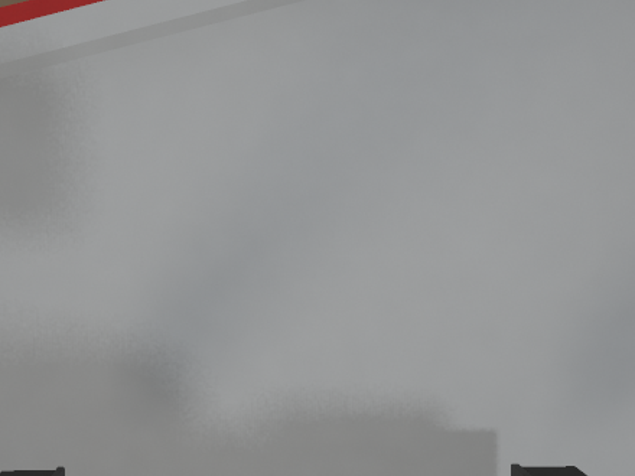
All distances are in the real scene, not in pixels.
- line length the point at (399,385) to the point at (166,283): 56 millimetres
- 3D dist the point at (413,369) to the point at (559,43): 78 millimetres
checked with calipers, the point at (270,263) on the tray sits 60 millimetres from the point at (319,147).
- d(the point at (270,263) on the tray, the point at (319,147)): 60 millimetres
